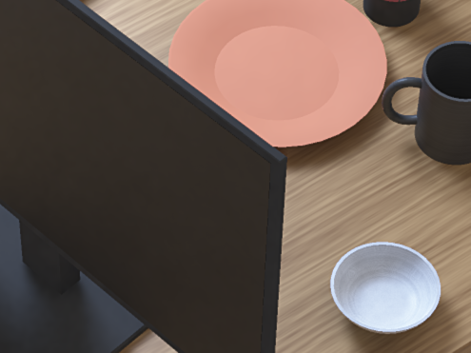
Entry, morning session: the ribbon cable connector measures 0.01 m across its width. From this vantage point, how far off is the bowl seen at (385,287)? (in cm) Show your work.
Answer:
Physical span ≈ 10.1 cm
Edges: (337, 263), (432, 311)
Apparent span = √((432 - 337)² + (311 - 263)²) = 106 px
Focal length ≈ 2310 px
Distance from the camera = focal length · physical span / apparent span = 2310 · 10.1 / 106 = 220.1 cm
